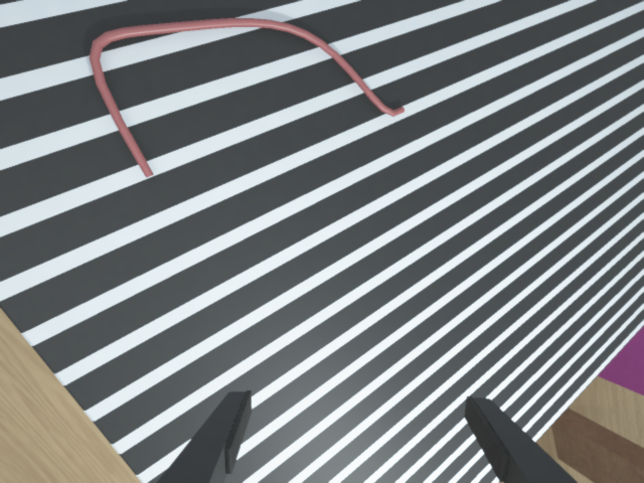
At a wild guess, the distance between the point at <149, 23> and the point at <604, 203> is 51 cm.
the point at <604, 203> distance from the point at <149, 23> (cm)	59
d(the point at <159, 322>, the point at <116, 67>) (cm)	17
